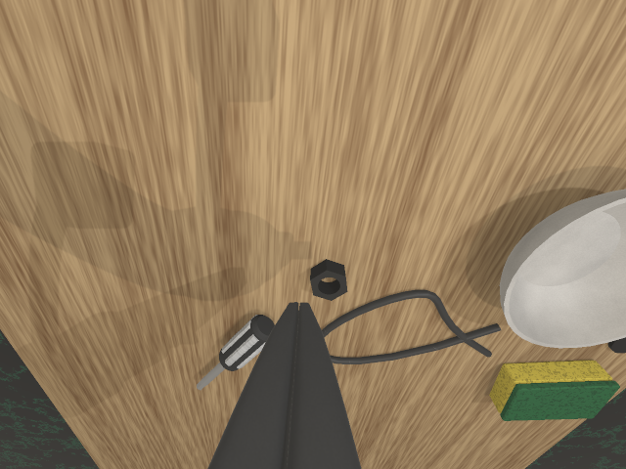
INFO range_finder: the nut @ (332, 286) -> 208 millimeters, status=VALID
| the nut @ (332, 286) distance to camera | 208 millimeters. |
